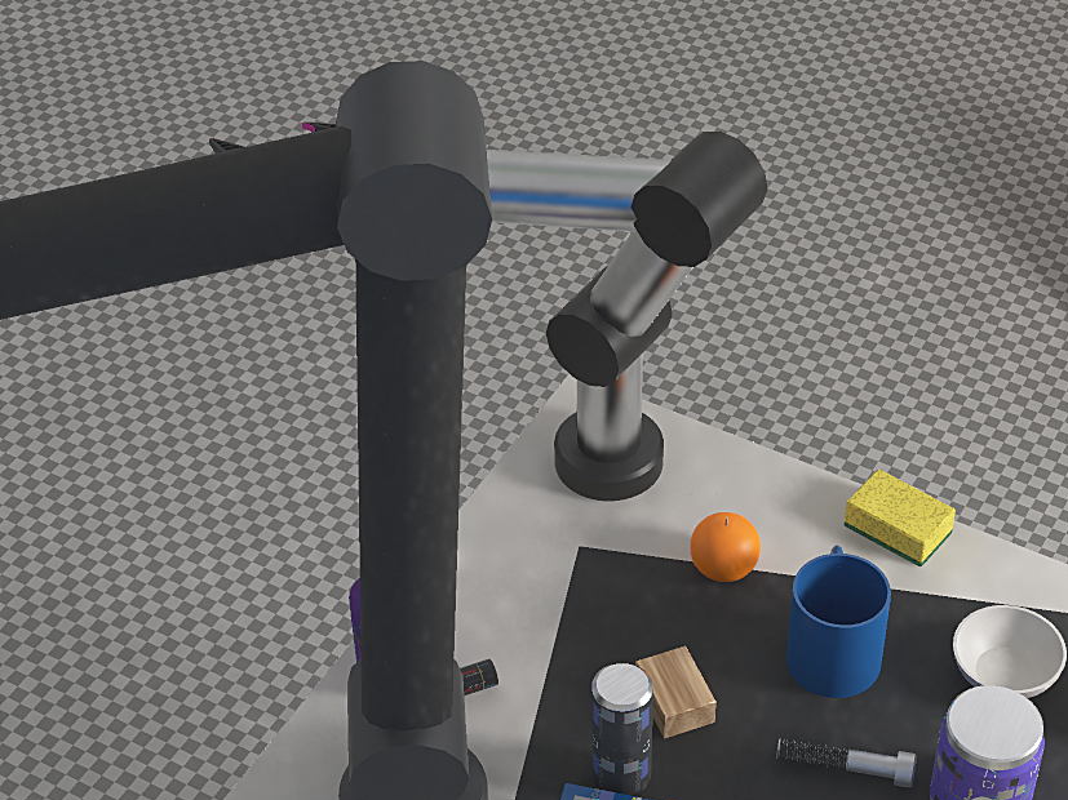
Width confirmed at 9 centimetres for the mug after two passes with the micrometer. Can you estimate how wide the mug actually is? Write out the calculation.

True size = 9.0 cm (given)
There's nothing to calculate: the width is 9.0 cm.
